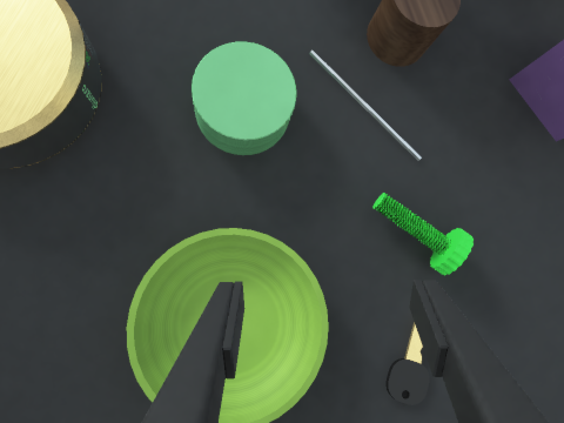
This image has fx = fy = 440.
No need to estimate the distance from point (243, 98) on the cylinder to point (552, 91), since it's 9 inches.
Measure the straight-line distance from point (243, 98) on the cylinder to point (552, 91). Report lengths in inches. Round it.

9 inches

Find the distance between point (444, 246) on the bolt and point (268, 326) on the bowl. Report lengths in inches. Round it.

~5 inches

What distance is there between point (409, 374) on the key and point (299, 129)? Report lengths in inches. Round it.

~7 inches

